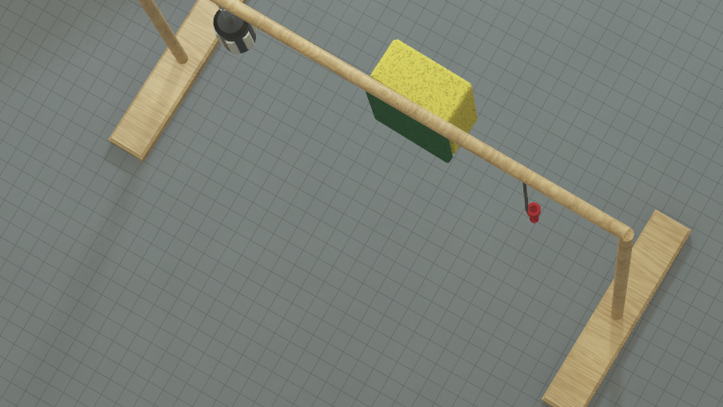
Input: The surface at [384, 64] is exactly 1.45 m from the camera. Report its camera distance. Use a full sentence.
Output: The distance between the lens and the surface at [384, 64] is 1.45 m.
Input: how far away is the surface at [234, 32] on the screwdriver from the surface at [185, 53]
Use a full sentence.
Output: A straight line from the surface at [234, 32] on the screwdriver to the surface at [185, 53] would be 0.26 m long.
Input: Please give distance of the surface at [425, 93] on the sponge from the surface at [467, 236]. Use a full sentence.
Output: The segment joining the surface at [425, 93] on the sponge and the surface at [467, 236] has a length of 0.32 m.
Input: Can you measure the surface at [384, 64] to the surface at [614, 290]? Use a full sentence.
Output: A straight line from the surface at [384, 64] to the surface at [614, 290] would be 0.26 m long.
